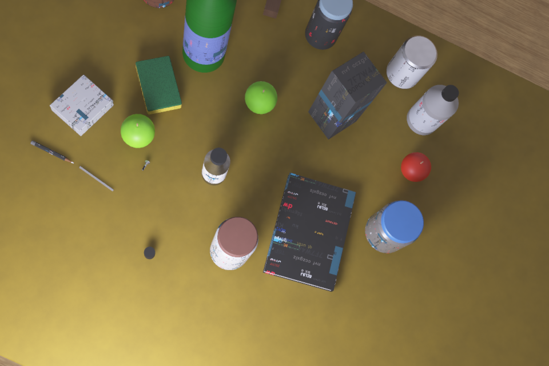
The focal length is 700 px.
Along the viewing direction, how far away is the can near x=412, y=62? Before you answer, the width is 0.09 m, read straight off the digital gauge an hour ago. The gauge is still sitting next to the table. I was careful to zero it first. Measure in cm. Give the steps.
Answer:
Real size ≈ 9.0 cm (as stated)
Edge pixels: (398, 50), (424, 73)
Size in the image = sqrt((424 - 398)^2 + (73 - 50)^2) = 35 px
Distance = focal length * real size / size in the image = 700 * 9.0 / 35 = 180.0 cm
